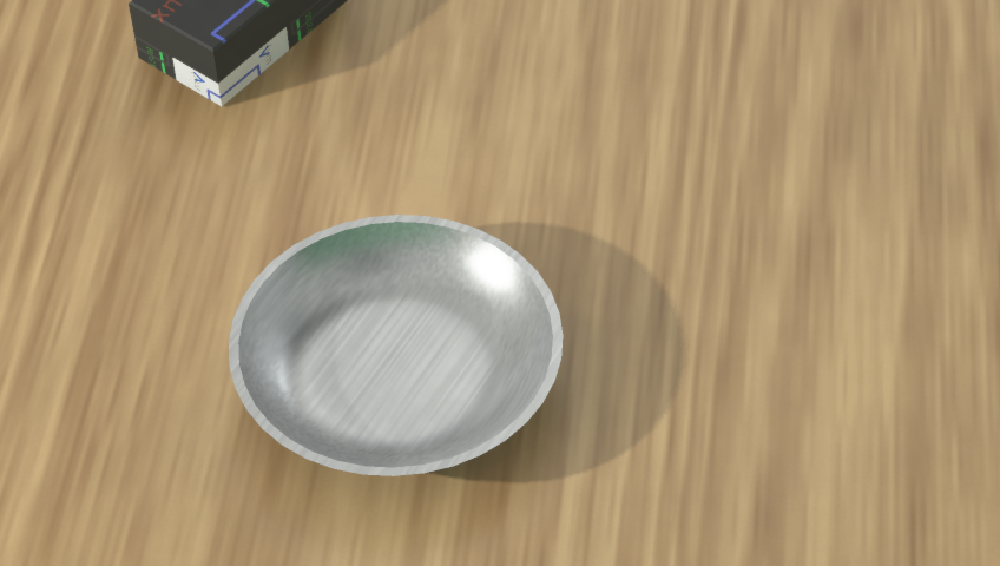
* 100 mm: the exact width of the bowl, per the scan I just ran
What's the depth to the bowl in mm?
Depth: 708 mm.

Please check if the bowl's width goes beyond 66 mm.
Yes

